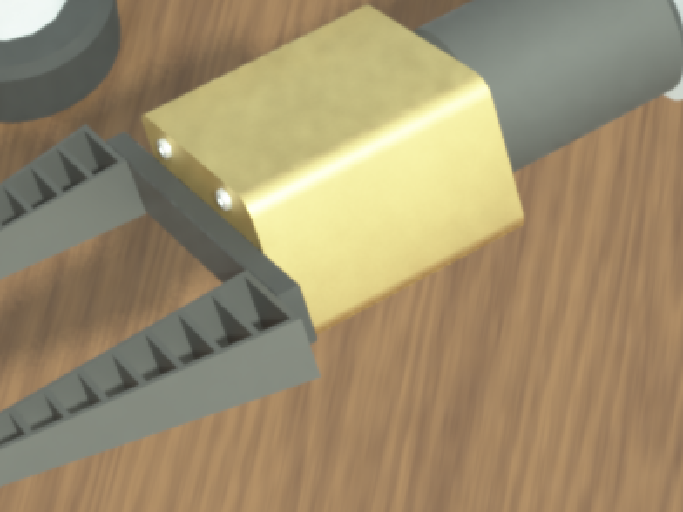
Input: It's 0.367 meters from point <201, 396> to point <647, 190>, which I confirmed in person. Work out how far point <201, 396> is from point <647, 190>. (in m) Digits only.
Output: 0.367
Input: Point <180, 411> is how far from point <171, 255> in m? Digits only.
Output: 0.339
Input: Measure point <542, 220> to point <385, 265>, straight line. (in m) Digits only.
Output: 0.312
